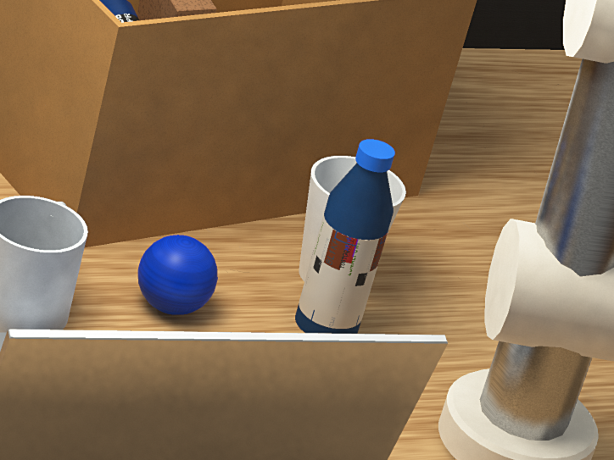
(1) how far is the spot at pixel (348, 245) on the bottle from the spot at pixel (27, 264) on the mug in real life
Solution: About 0.27 metres.
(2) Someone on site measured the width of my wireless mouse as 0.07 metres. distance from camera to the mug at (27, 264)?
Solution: I'd say 2.14 metres.
